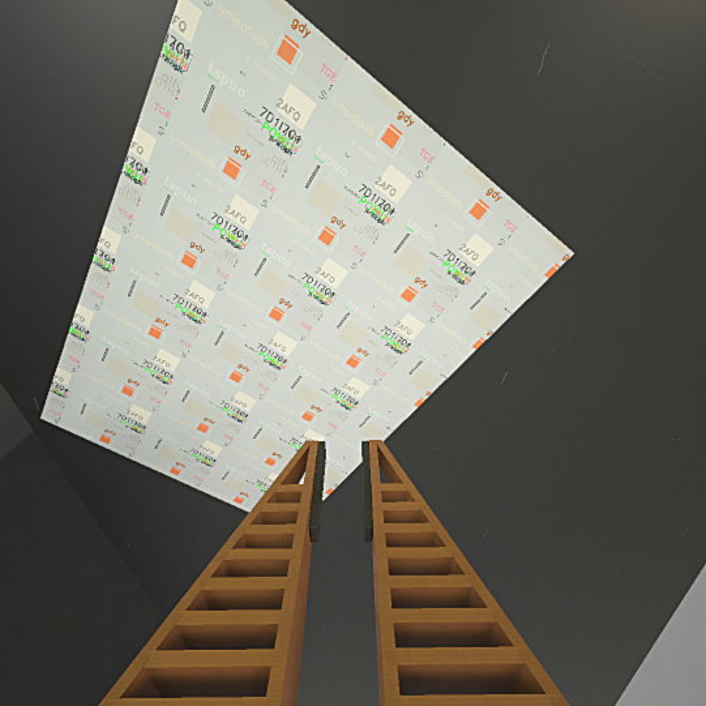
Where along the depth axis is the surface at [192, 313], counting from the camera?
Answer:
0.22 meters
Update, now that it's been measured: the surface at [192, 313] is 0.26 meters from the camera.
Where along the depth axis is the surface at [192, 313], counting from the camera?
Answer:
0.26 meters
